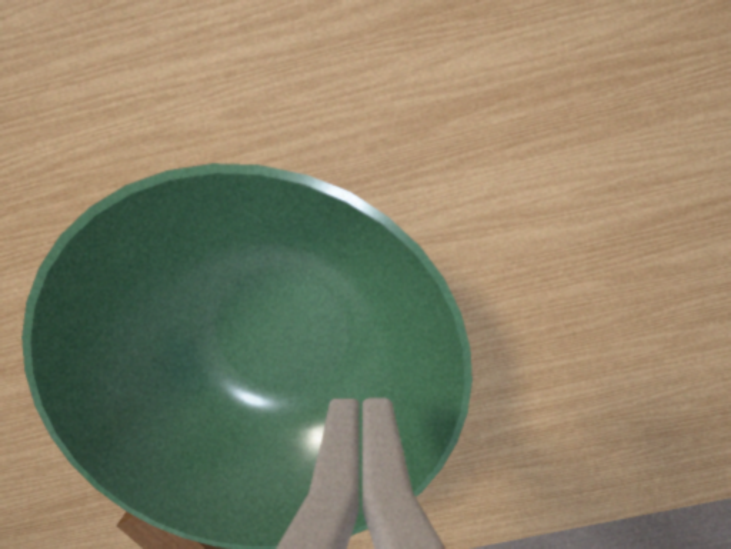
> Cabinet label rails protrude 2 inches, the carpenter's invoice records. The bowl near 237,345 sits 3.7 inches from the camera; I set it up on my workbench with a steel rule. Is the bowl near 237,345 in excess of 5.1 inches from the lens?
no
